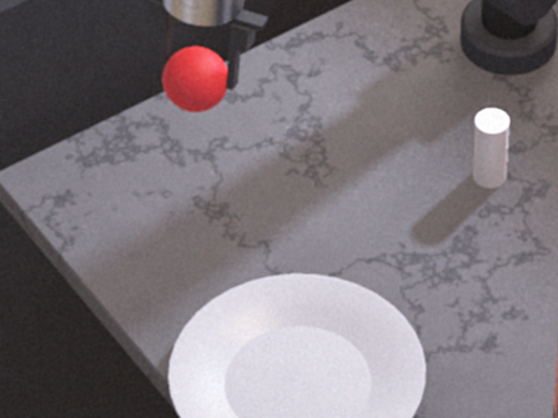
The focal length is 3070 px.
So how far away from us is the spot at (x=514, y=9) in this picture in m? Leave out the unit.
3.1

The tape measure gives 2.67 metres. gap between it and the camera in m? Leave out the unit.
2.67

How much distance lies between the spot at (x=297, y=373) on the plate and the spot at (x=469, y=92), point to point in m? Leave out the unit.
0.36

